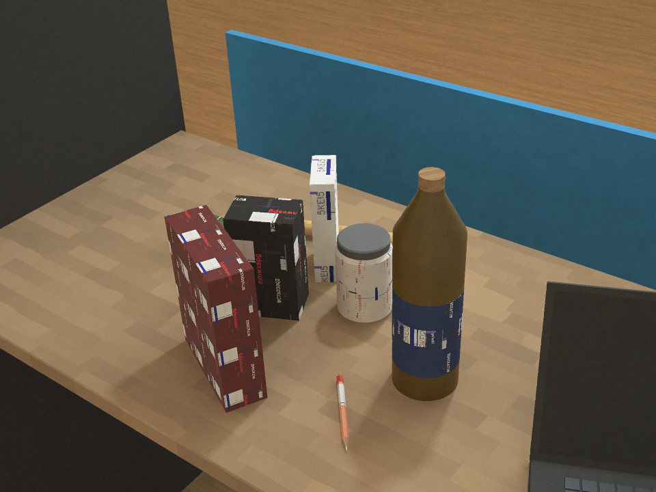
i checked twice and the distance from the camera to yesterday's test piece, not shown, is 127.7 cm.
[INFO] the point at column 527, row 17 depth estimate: 493.1 cm
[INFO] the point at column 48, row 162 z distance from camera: 153.5 cm
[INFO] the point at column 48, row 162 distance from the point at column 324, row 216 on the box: 57.1 cm
